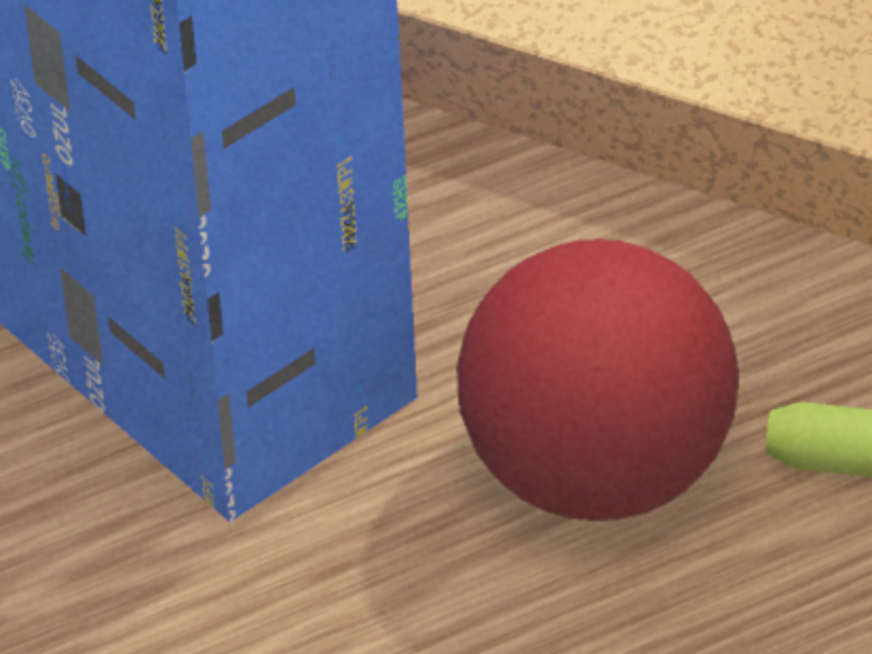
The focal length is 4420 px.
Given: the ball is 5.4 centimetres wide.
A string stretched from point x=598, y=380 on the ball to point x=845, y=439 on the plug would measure 6.4 centimetres.
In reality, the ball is 5.4 centimetres wide.
